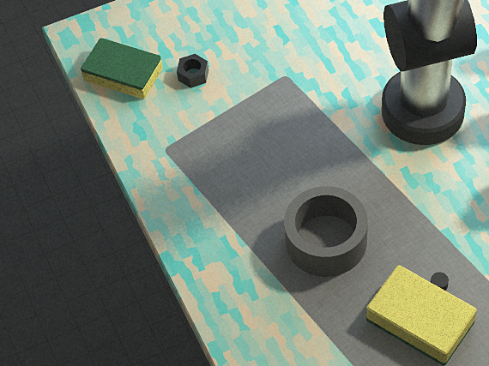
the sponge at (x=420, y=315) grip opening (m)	0.08
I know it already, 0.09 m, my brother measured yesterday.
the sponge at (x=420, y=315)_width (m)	0.09
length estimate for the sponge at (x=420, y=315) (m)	0.13
